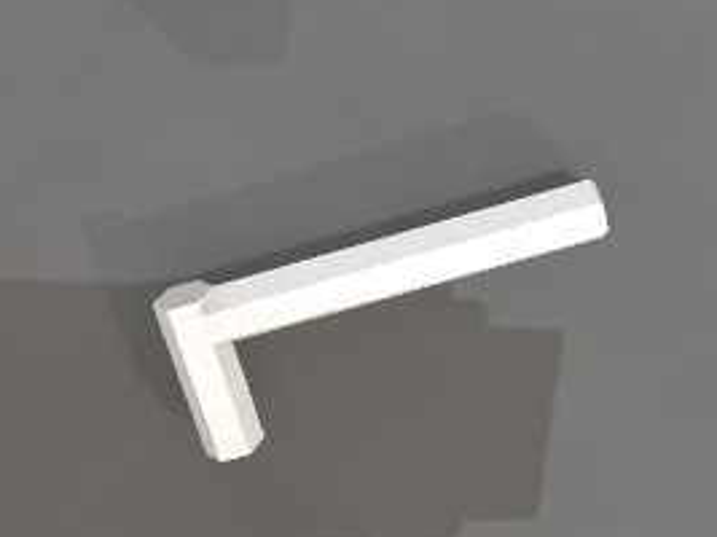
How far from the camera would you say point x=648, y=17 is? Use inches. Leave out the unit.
5.7

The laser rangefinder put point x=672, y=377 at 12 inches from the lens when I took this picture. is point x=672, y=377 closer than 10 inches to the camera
no

